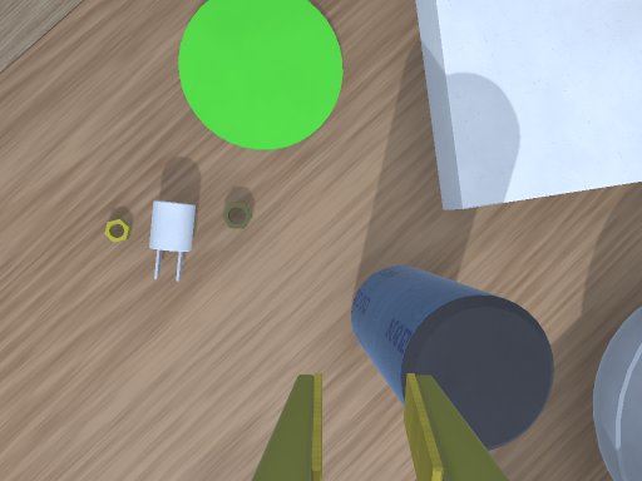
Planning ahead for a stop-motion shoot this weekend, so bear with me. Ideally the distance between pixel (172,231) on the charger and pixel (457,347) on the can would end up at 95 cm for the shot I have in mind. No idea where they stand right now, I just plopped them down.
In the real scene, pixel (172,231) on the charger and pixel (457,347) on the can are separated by 16.9 cm, point to point.
